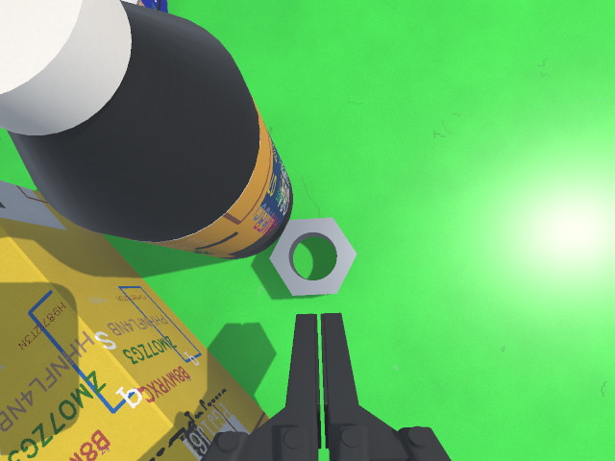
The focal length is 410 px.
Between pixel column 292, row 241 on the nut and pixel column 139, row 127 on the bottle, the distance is 105 mm.
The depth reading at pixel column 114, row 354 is 125 mm.
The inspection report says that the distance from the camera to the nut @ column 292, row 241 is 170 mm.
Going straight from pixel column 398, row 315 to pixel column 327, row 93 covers 107 mm.
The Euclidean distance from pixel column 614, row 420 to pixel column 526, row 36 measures 171 mm.
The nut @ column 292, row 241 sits 170 mm from the camera.
